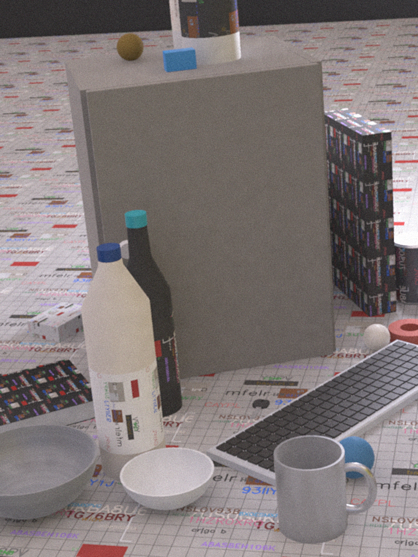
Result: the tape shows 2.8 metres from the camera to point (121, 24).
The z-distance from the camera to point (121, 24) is 2.8 metres.
